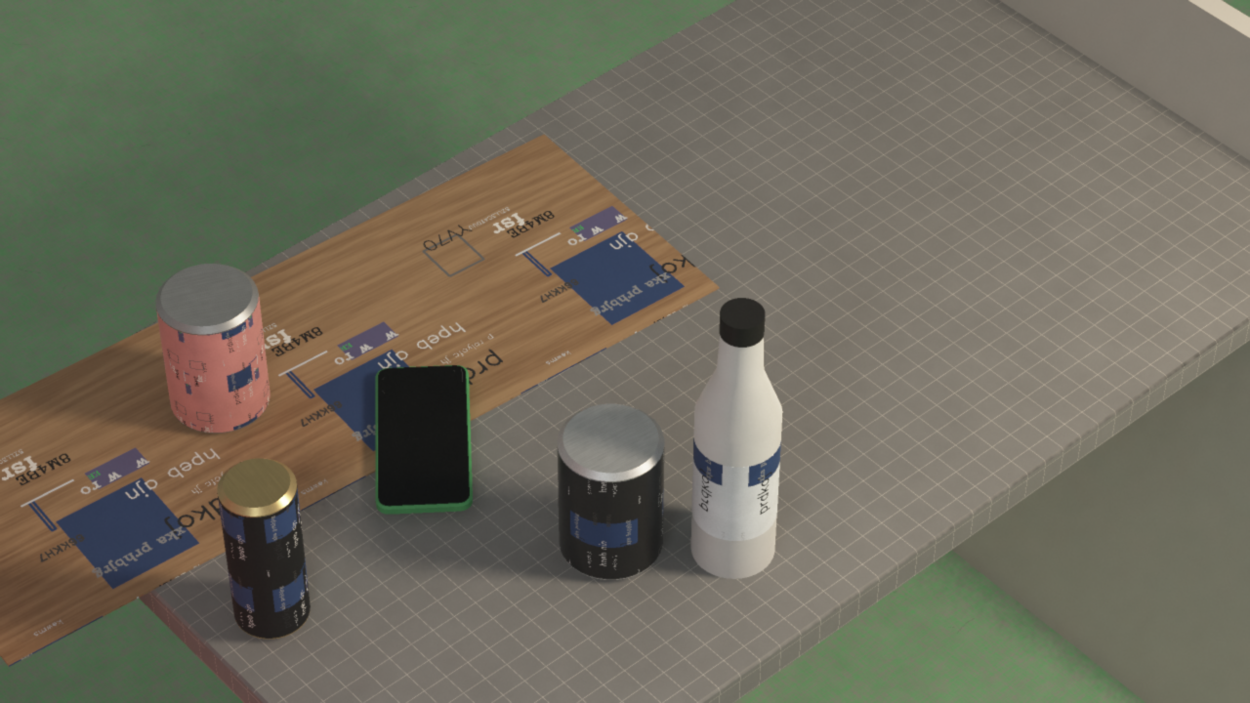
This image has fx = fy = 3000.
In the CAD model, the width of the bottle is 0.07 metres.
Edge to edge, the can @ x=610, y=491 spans 0.09 metres.
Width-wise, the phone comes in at 0.08 metres.
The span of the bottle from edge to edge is 0.07 metres.
